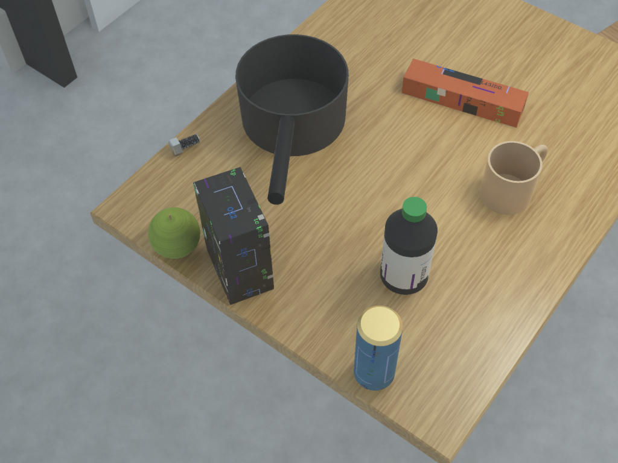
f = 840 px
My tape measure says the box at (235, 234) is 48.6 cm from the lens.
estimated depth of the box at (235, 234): 48.6 cm
